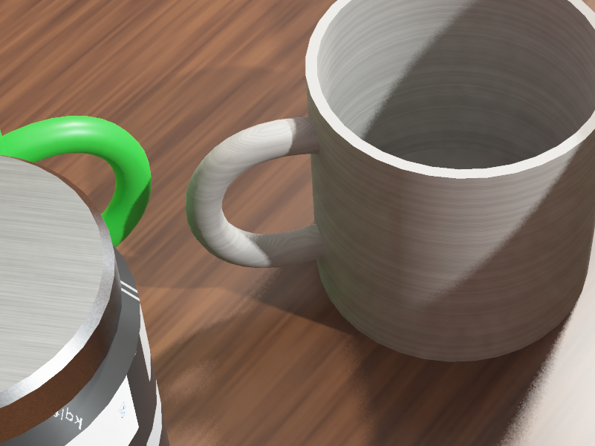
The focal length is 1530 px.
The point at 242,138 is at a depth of 401 mm.
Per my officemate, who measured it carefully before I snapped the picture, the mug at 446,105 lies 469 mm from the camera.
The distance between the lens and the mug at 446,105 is 469 mm.
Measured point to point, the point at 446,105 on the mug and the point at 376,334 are 78 mm apart.
